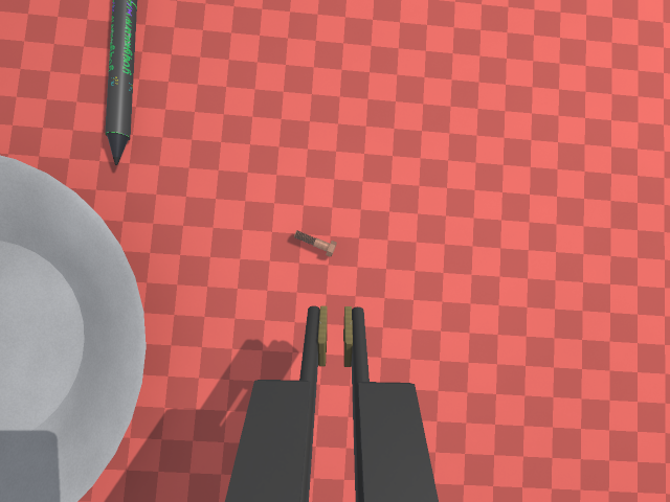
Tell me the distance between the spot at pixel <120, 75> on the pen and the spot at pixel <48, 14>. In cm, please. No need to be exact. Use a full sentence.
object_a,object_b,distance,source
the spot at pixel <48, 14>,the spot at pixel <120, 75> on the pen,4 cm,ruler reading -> The Euclidean distance from the spot at pixel <120, 75> on the pen to the spot at pixel <48, 14> measures 4 cm.
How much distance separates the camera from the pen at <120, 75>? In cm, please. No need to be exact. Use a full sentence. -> The distance between the lens and the pen at <120, 75> is 10 cm.
